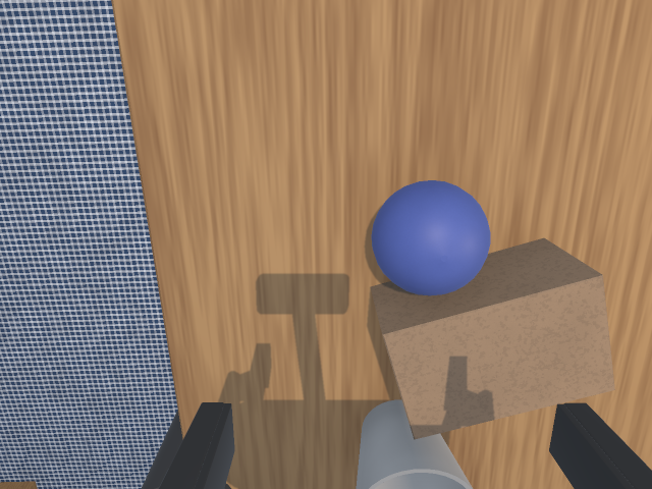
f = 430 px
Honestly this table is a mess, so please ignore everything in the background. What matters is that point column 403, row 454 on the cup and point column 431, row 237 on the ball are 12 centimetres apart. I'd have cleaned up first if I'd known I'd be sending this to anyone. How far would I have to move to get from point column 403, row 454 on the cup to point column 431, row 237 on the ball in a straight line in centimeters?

12 cm

